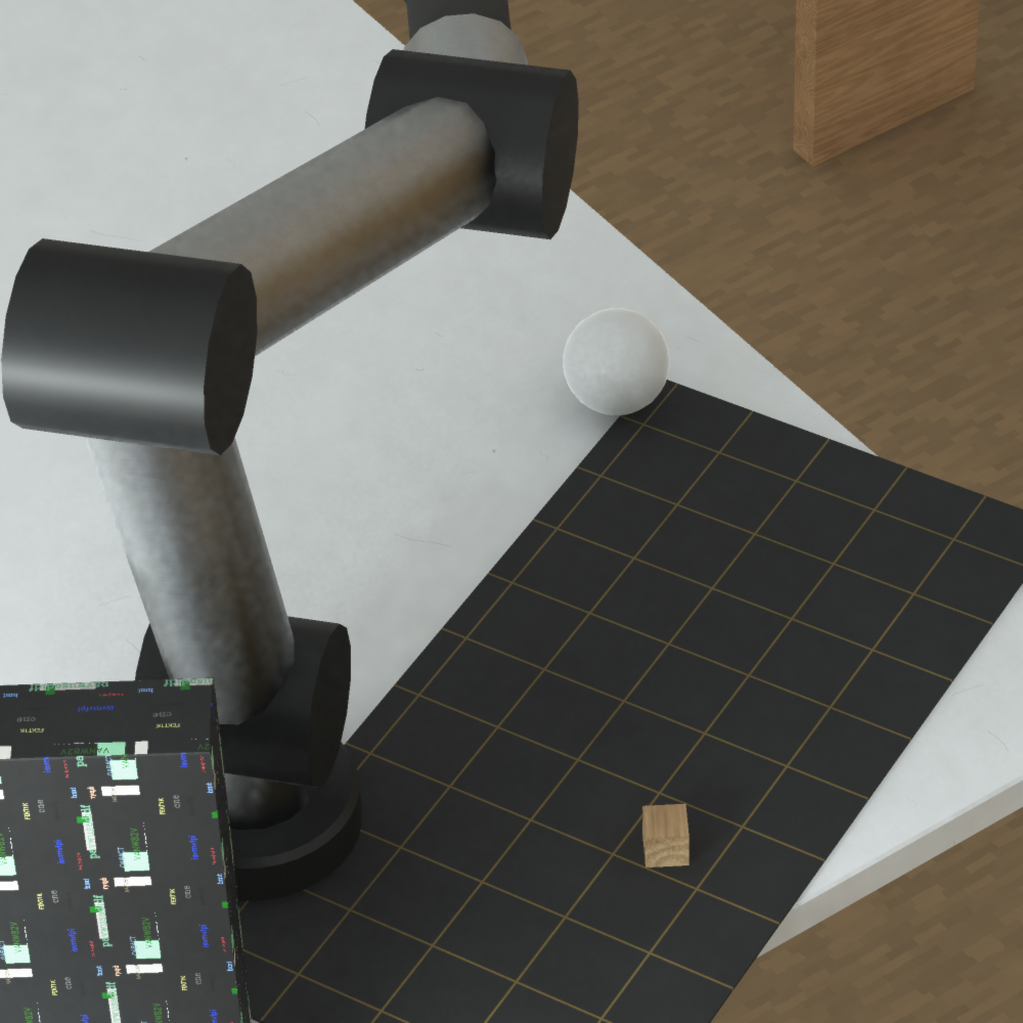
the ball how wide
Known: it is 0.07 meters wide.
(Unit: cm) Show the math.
True size ≈ 7.0 cm (your figure)
There's nothing to calculate: the width is 7.0 cm.
